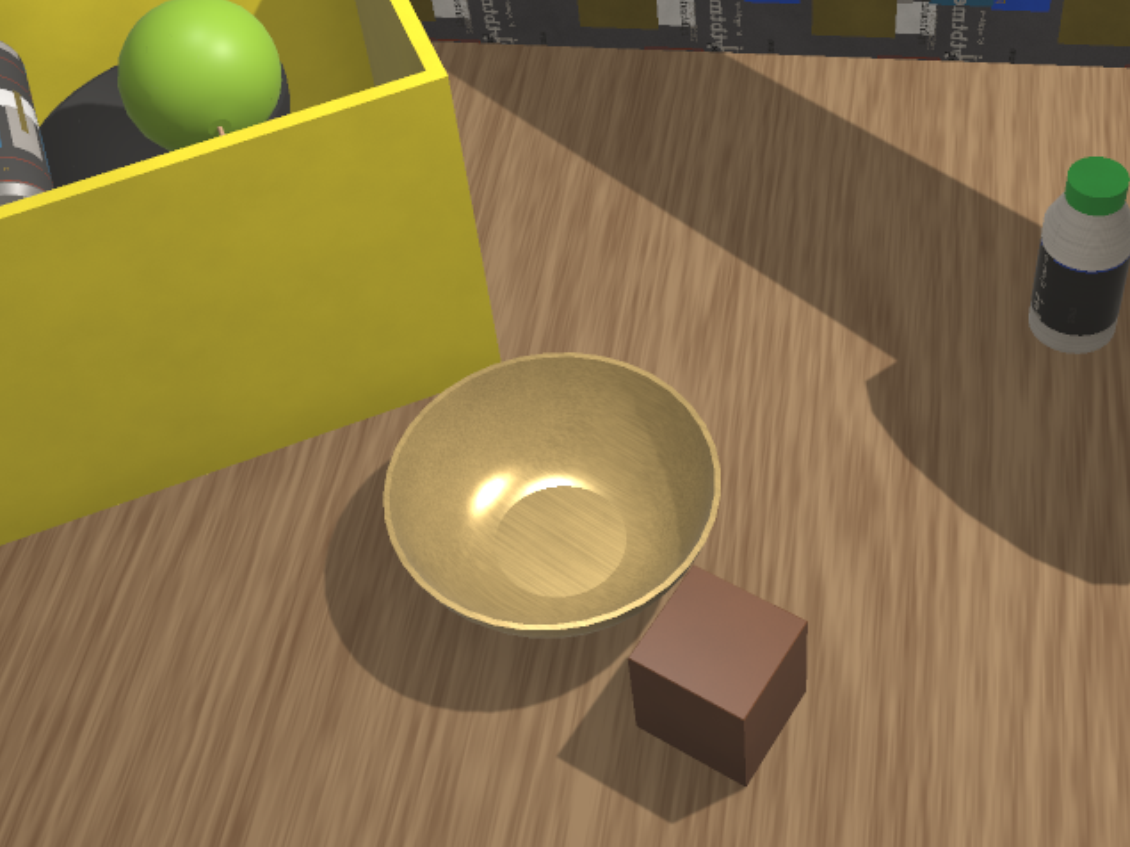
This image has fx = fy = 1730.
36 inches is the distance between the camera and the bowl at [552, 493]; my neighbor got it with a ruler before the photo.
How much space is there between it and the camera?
The camera is 36 inches from the bowl at [552, 493].
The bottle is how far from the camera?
The camera is 34.9 inches from the bottle.
